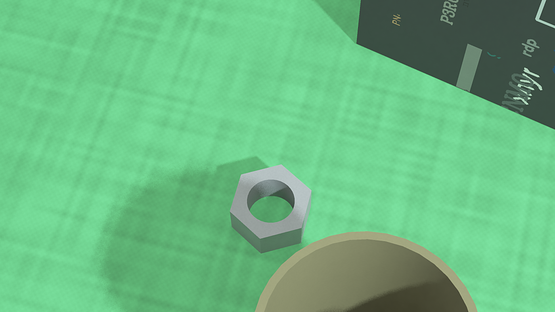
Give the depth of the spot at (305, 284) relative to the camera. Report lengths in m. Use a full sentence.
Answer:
Along the camera's viewing axis, the spot at (305, 284) is 0.36 metres out.
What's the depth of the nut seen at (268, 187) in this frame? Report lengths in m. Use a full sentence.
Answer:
The range from the camera to the nut seen at (268, 187) is 0.449 metres.
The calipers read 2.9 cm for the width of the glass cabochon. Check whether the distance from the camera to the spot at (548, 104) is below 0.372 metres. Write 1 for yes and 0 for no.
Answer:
0
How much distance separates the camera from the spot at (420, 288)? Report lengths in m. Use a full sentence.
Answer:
The spot at (420, 288) has a depth from the camera of 0.359 metres.
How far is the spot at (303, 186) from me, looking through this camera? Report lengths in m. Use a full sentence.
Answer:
The camera is separated from the spot at (303, 186) by 0.44 metres.
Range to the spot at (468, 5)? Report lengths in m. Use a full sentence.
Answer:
The range from the camera to the spot at (468, 5) is 0.428 metres.
